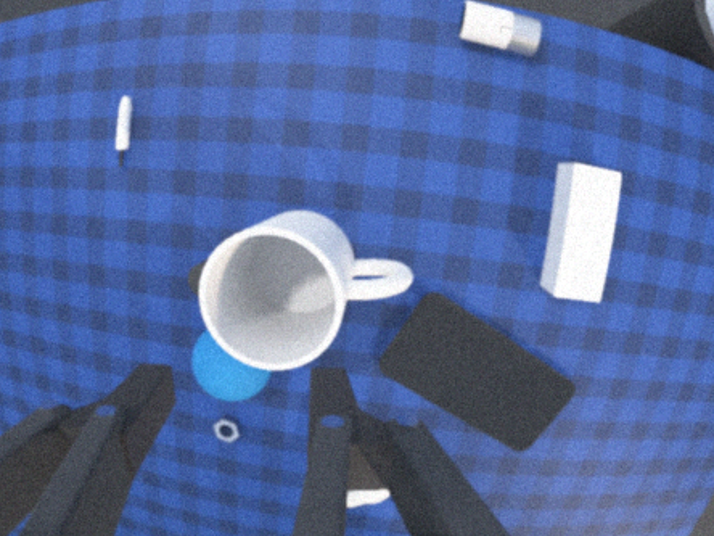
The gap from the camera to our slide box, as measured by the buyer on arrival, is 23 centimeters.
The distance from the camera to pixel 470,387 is 31.6 centimeters.
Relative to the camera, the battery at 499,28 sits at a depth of 24.7 centimeters.
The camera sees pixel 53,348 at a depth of 34.2 centimeters.
